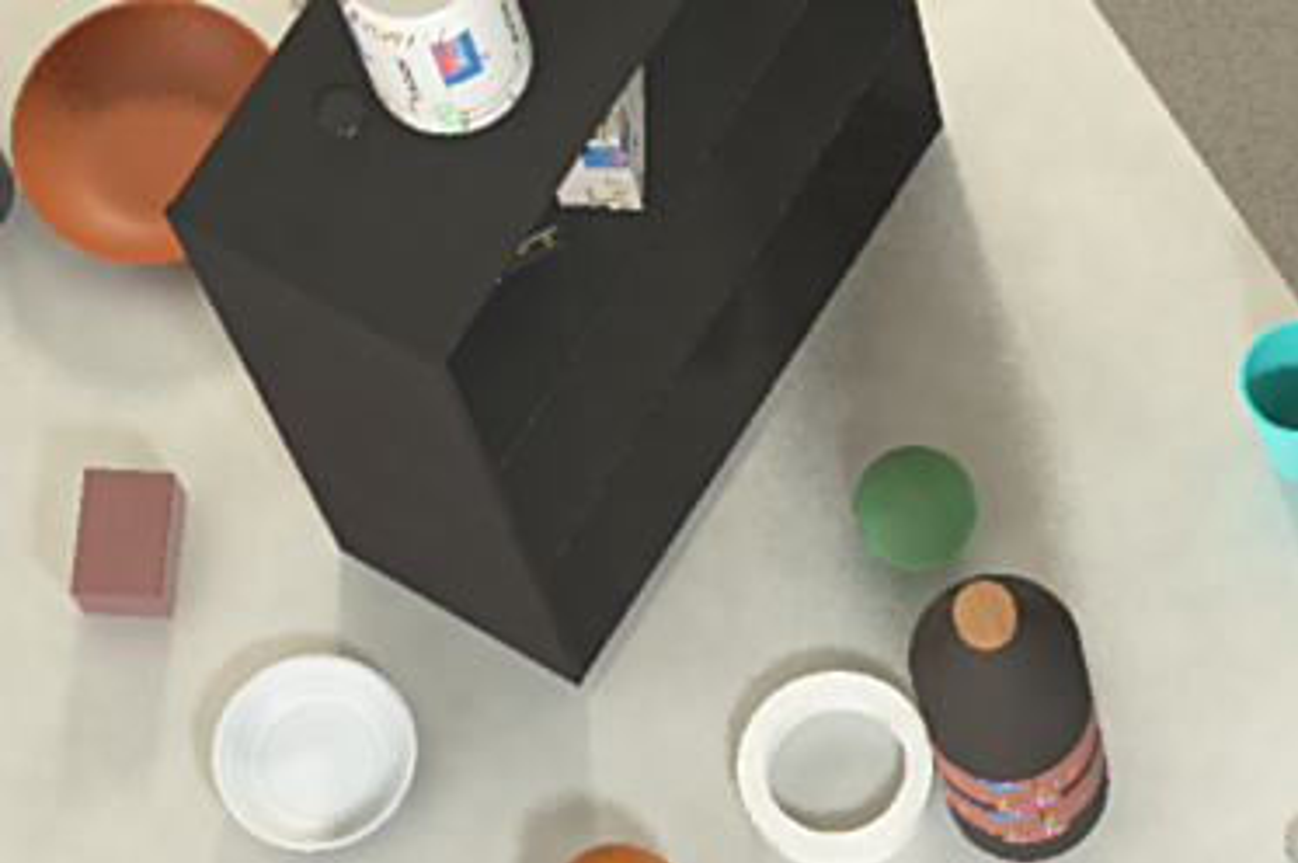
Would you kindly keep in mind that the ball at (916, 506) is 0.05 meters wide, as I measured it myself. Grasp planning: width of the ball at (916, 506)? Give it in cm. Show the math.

Real size = 5.0 cm (from the question)
No estimate is needed, so the answer is 5.0 cm.
